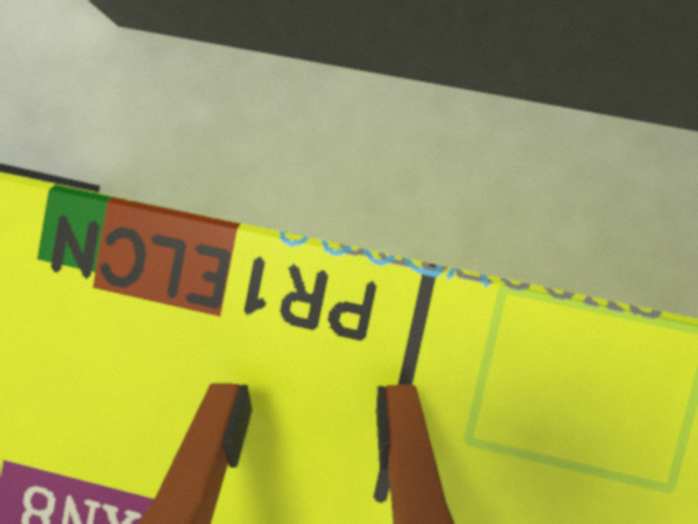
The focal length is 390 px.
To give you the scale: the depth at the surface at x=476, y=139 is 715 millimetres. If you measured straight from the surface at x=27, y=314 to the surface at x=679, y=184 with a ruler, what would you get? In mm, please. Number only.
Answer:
910
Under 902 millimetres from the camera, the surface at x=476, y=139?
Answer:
yes
